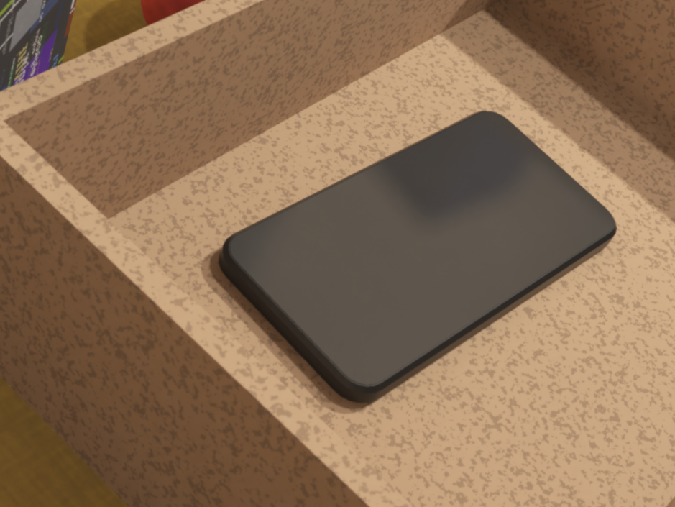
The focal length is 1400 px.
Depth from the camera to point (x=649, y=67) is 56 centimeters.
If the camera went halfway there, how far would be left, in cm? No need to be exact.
28 centimeters
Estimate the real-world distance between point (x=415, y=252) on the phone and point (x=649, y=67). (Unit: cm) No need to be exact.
16 centimeters
